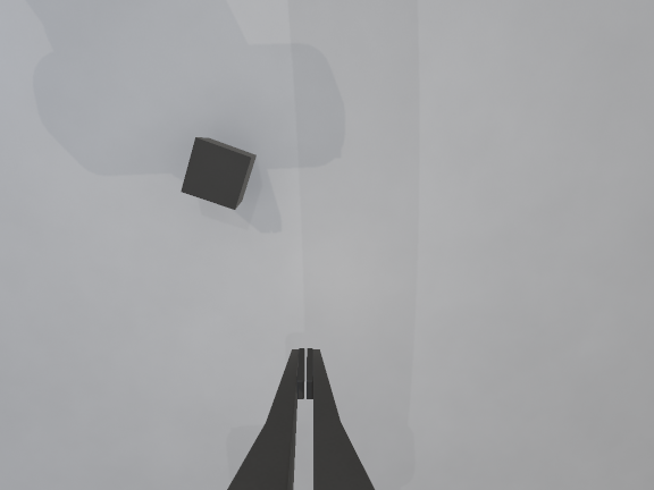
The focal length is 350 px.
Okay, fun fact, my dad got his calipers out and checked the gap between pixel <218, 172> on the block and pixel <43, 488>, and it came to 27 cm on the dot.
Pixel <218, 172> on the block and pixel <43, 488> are 27 cm apart.
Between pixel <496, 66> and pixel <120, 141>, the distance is 21 cm.
